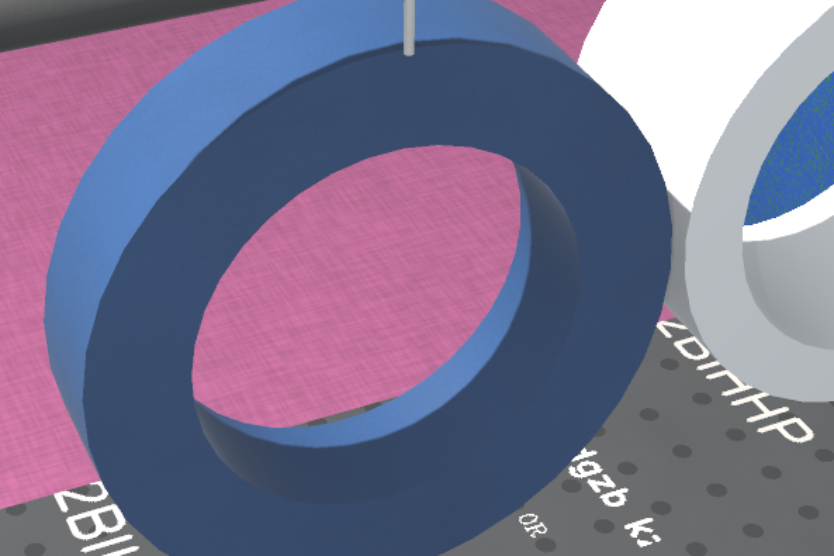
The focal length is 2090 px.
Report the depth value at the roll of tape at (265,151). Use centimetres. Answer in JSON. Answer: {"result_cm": 34.5}
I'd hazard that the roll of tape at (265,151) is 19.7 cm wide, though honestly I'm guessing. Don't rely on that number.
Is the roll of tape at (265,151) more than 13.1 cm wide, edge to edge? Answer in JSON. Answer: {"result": false}
